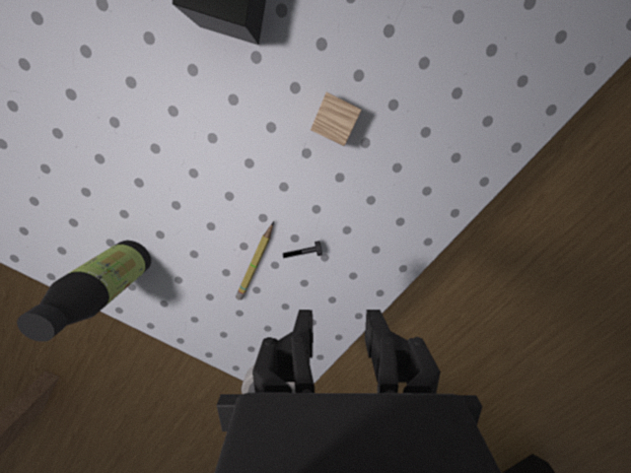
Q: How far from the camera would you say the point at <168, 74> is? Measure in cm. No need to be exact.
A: About 29 cm.
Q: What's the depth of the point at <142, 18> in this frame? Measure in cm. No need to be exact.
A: About 27 cm.
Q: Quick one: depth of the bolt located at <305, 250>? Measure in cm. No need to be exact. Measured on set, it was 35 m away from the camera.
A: About 35 cm, going by the photo. Is 35 m a typo?
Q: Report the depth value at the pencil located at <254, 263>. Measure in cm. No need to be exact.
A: About 36 cm.
